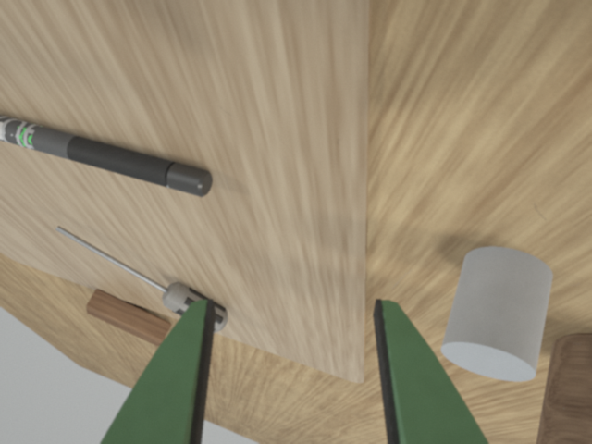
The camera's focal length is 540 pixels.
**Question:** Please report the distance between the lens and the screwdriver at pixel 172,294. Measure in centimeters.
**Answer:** about 32.1 cm

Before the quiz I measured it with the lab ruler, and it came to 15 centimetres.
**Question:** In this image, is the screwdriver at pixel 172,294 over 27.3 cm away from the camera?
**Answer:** no

